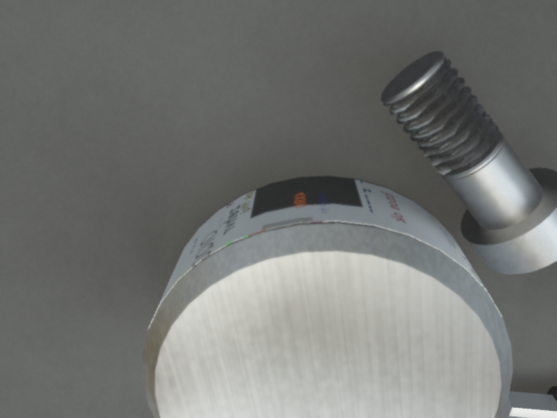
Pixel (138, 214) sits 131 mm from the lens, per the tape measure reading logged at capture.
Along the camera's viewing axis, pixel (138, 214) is 131 mm out.
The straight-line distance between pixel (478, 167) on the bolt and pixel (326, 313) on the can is 44 mm.
